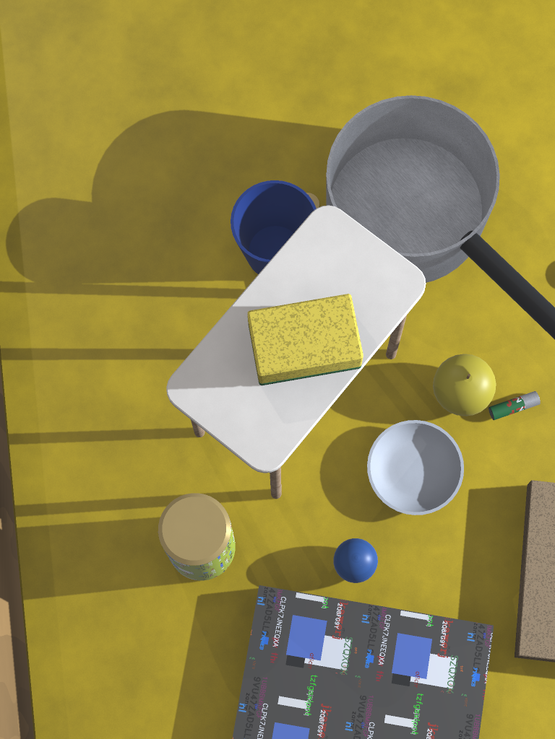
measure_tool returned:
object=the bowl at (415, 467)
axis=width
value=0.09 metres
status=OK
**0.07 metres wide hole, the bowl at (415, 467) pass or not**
no

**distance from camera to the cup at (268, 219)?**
around 1.45 metres

